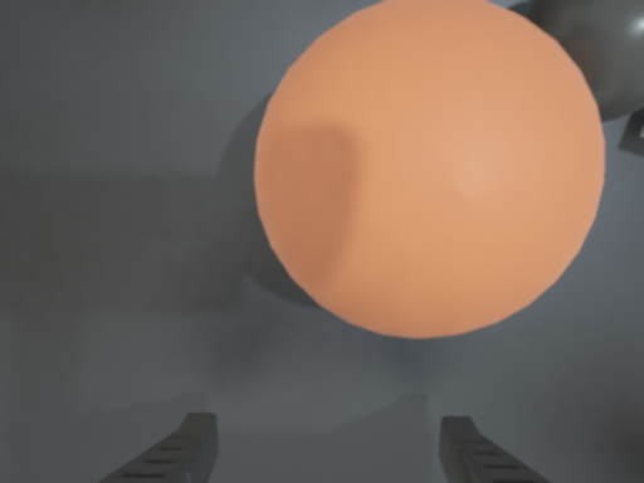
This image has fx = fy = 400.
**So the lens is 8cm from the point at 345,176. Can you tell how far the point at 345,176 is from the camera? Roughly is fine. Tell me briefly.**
It's 8cm.

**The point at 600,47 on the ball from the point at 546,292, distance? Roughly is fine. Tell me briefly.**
It comes to 10cm.

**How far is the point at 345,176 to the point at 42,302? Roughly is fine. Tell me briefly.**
Straight line: 17cm.

